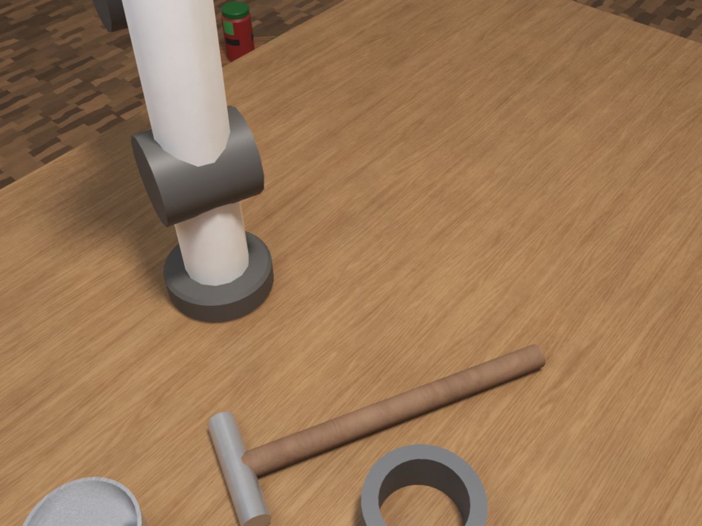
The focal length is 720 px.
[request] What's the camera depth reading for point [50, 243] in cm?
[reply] approximately 87.3 cm
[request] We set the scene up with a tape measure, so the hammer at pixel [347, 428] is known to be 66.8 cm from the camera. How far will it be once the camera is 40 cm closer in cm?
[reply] 26.8 cm
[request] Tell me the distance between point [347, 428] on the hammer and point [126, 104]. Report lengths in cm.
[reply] approximately 235.9 cm
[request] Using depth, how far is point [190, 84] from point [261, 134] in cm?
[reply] approximately 43.3 cm
